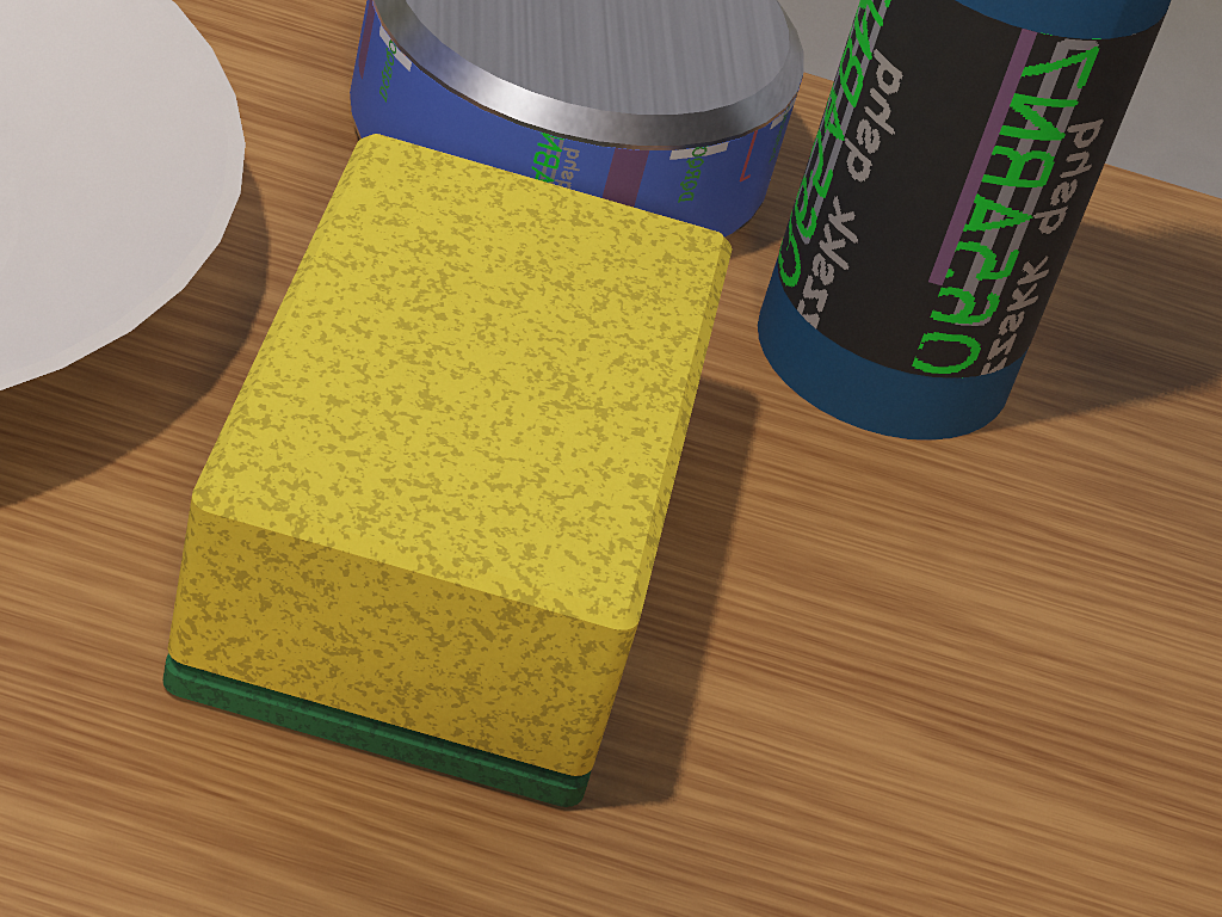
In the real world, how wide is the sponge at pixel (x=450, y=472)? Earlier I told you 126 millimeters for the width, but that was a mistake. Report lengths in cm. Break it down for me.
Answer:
Depth ≈ 39.3 cm
Edges: (235, 403), (662, 525)
Apparent span = sqrt((662 - 235)^2 + (525 - 403)^2) = 444 px
Focal length ≈ 2680 px
Physical span = depth * apparent span / focal length = 39.3 * 444 / 2680 = 6.5 cm
